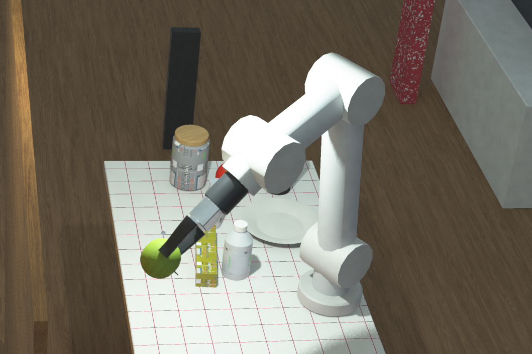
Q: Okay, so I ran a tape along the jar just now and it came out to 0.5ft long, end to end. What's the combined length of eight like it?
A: Going by the figure you gave, it's 4ft.
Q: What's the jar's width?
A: 0.3ft wide.
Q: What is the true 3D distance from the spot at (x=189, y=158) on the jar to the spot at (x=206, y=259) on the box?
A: It comes to 1.1ft.
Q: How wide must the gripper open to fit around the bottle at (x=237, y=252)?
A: 0.2ft wide.
